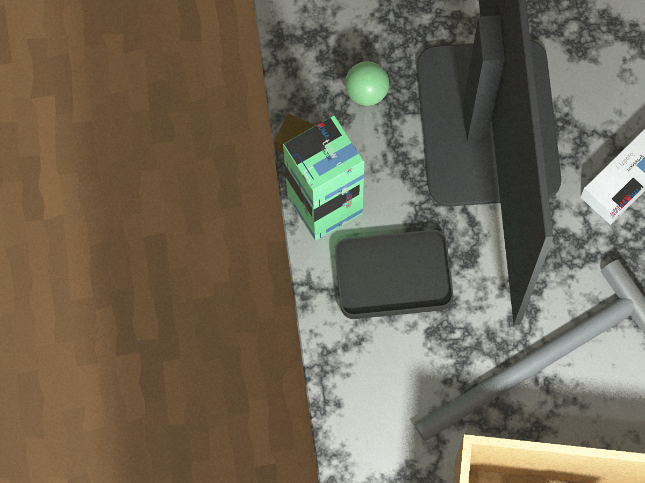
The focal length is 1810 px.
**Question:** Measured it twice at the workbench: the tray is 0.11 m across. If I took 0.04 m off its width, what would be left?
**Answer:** 0.07 m

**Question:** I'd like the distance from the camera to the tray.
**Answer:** 1.76 m

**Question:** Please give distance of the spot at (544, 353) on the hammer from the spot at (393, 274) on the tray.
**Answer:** 0.17 m

